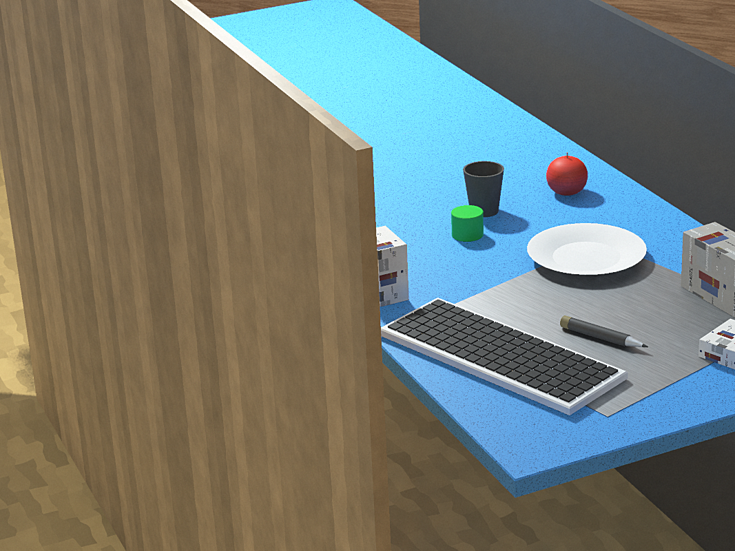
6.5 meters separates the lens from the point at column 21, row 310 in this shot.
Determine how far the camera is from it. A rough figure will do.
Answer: 6.5 meters
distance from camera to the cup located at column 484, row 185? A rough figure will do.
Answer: ~4.1 meters
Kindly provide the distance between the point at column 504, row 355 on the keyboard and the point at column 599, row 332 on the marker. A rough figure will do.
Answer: ~0.2 meters
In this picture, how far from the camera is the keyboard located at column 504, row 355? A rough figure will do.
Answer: ~3.5 meters
